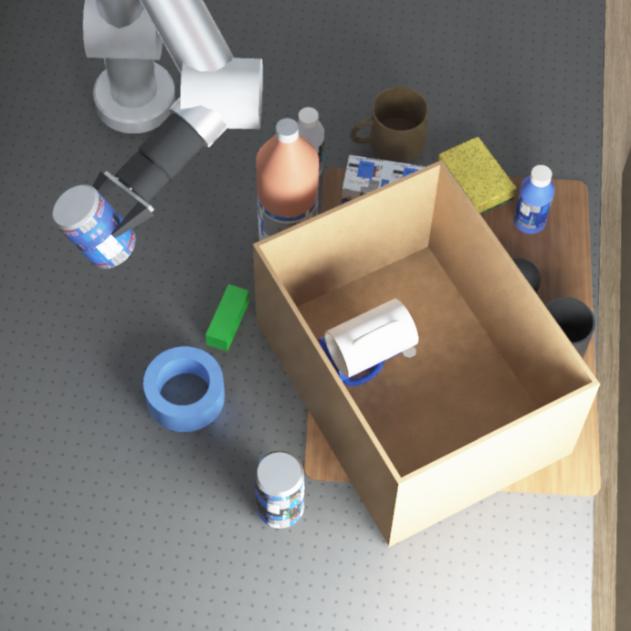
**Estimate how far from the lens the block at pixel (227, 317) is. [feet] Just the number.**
7.1

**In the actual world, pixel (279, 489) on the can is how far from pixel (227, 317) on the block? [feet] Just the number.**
1.1

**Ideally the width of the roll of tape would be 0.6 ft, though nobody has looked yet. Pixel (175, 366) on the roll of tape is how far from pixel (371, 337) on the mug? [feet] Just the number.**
1.1

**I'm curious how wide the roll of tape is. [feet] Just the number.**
0.4

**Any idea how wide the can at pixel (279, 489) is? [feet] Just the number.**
0.2

